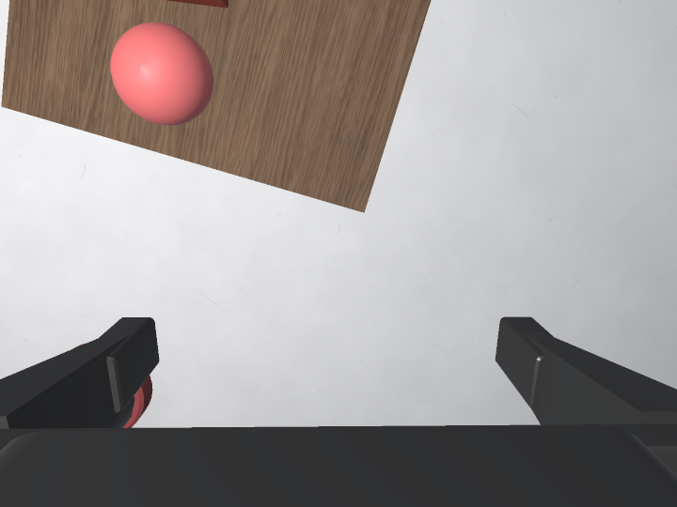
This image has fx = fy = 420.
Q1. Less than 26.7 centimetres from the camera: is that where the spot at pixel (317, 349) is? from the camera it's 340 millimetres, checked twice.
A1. No.

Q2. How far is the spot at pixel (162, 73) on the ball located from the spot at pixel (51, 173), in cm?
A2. A straight line from the spot at pixel (162, 73) on the ball to the spot at pixel (51, 173) would be 13.8 centimetres long.

